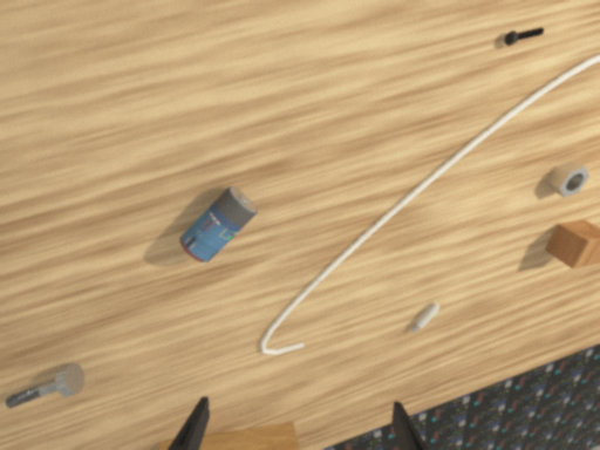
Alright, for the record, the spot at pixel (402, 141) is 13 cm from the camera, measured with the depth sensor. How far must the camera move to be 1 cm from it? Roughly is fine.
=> 12 cm.
